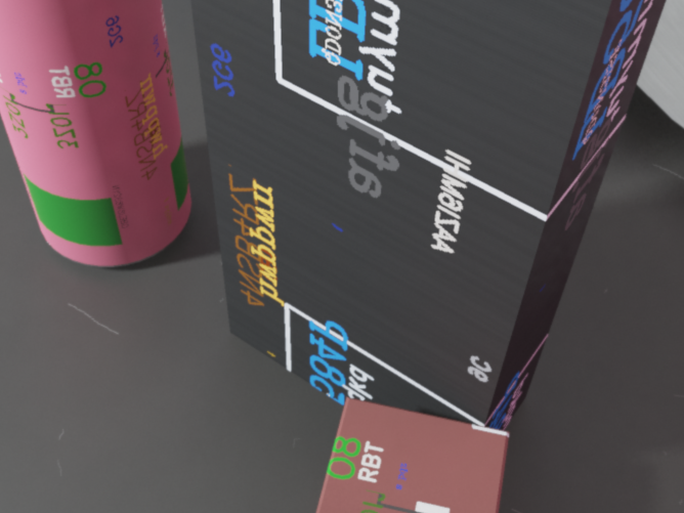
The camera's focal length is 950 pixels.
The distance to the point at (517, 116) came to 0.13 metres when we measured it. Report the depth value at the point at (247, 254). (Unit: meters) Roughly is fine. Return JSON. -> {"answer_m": 0.2}
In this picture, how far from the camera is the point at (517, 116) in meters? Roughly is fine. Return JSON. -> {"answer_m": 0.13}
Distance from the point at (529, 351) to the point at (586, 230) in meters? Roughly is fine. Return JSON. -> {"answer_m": 0.08}
